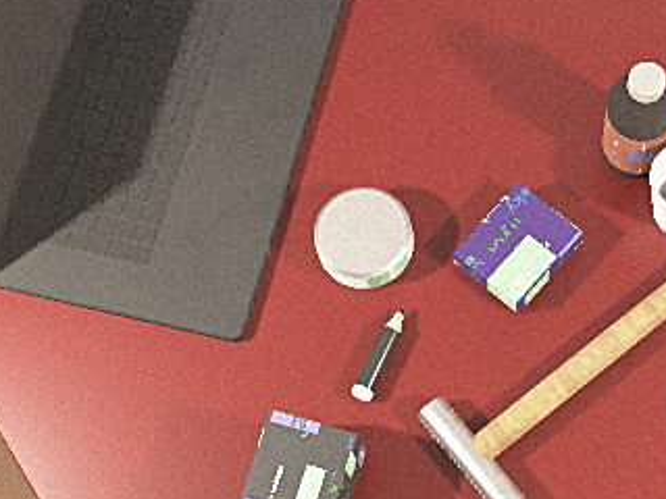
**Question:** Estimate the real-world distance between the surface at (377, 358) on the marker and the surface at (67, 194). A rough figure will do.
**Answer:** approx. 1 foot

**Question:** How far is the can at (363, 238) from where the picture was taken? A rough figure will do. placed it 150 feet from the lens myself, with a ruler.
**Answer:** 150 feet can't be right. It looks like about 4 feet.

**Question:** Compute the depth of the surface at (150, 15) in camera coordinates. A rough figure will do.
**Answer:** approx. 5 feet

